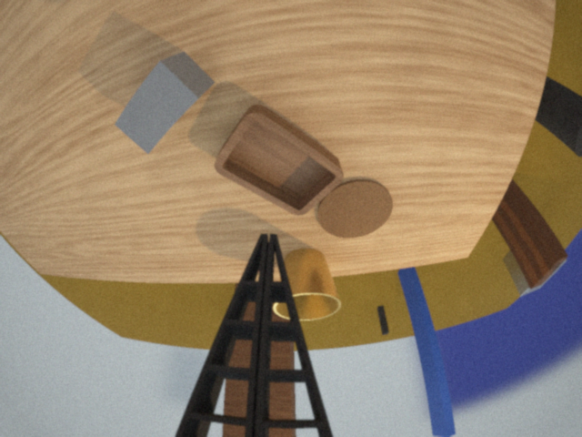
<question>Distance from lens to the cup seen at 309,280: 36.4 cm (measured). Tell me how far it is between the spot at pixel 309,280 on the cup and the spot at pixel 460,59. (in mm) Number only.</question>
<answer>367</answer>
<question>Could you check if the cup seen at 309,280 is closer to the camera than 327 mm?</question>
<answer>No.</answer>
